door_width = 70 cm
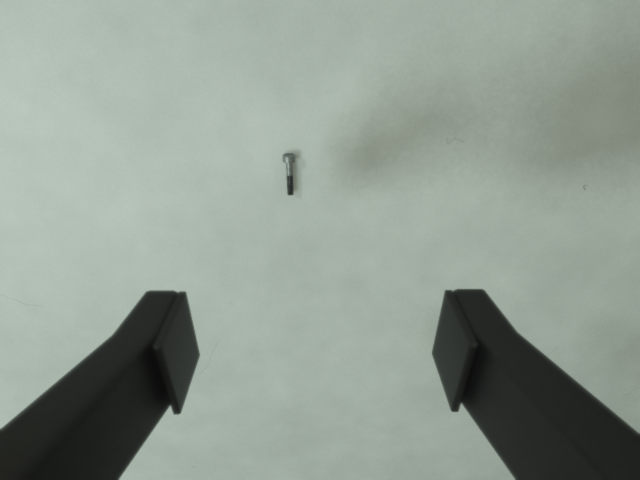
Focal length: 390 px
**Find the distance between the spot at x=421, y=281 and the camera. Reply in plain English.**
Looks like 21.4 cm.

